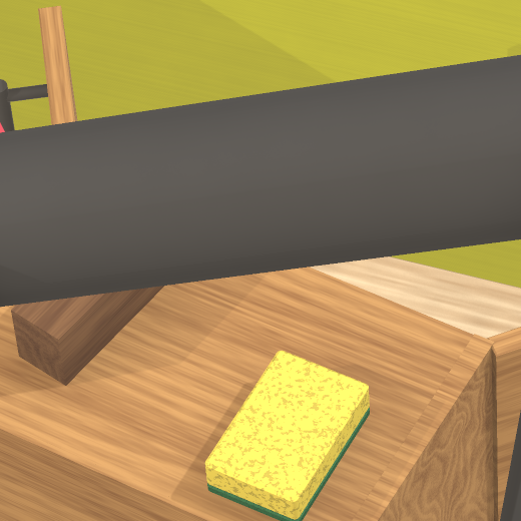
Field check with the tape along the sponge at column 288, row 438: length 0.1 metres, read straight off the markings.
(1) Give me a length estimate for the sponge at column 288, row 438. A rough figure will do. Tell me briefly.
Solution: 0.1 metres.
